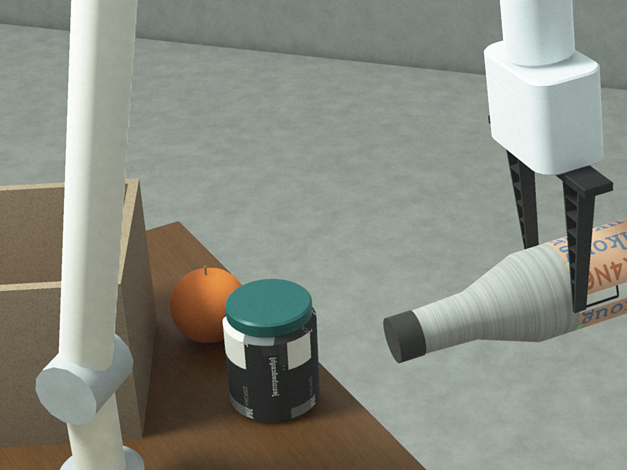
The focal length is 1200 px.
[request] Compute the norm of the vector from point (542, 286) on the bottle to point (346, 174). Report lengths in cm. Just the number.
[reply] 280.6
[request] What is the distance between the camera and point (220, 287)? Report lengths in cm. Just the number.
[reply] 121.5
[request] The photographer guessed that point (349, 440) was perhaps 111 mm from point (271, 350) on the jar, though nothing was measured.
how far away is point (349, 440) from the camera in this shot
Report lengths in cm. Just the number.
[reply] 110.4
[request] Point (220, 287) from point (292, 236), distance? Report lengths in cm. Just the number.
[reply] 202.4
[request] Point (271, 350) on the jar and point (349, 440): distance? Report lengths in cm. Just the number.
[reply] 11.3
